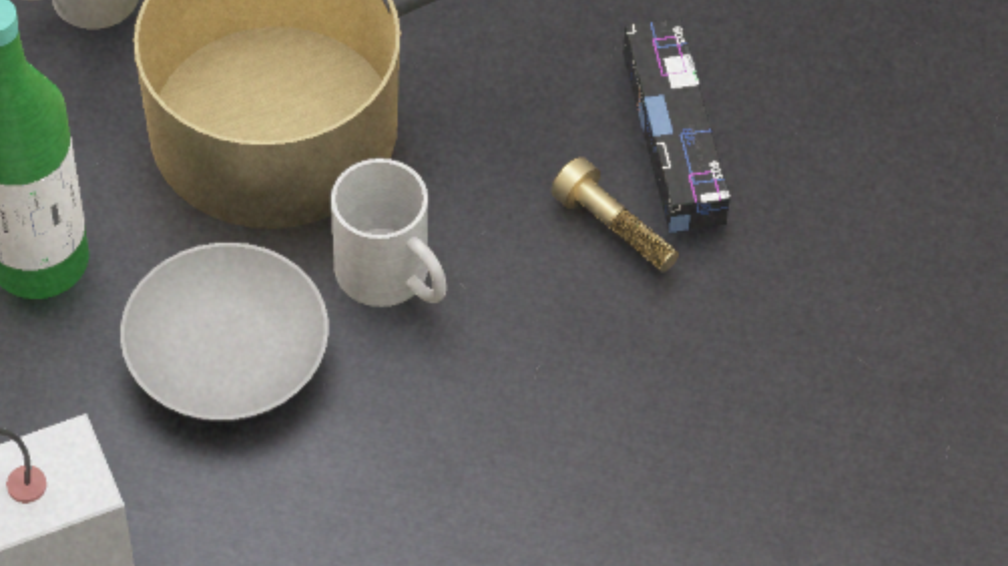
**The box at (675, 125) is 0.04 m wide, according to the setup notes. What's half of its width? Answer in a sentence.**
That comes to 0.02 m.

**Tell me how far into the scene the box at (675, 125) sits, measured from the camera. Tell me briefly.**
1.87 m.

